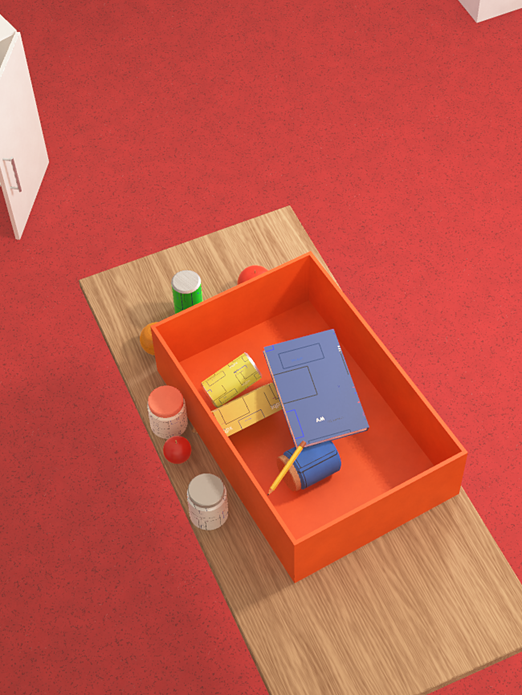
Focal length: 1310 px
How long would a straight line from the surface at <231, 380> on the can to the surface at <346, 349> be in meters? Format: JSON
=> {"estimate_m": 0.31}
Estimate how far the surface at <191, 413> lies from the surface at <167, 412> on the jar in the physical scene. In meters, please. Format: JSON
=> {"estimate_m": 0.07}
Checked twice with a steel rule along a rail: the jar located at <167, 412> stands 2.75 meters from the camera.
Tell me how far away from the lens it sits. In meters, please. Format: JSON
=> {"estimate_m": 2.75}
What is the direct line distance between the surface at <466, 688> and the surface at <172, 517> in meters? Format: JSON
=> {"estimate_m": 0.93}
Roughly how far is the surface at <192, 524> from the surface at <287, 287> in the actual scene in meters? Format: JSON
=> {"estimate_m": 0.59}
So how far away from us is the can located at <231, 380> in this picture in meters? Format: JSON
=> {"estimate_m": 2.79}
